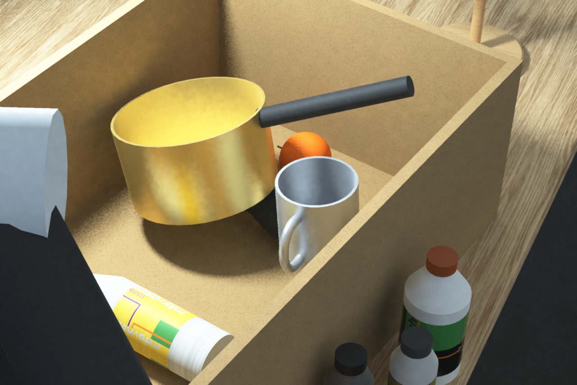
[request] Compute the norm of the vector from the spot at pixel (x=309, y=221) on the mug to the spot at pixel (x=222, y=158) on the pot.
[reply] Roughly 127 mm
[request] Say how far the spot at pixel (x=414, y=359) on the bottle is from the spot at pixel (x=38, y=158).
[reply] Roughly 635 mm
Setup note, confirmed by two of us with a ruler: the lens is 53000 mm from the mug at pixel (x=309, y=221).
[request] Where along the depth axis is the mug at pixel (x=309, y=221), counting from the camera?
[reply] That 53000 mm doesn't fit this picture. I'd estimate 1373 mm.
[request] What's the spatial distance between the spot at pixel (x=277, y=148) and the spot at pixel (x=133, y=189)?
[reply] Roughly 245 mm
